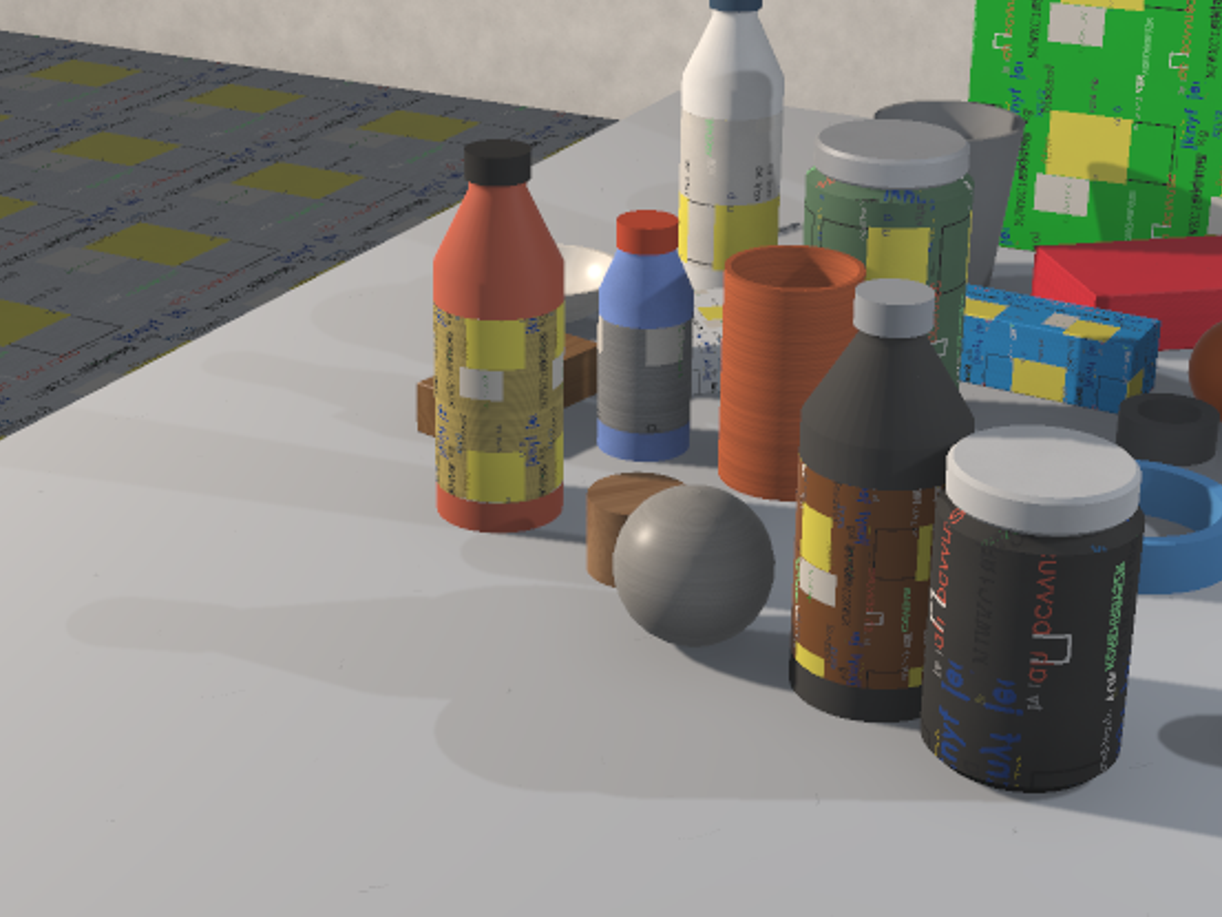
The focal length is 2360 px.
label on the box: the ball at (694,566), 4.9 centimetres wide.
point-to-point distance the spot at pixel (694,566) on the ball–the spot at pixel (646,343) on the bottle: 16.1 centimetres.
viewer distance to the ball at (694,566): 71.8 centimetres.
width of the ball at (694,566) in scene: 4.9 centimetres.
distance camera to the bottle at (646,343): 86.3 centimetres.
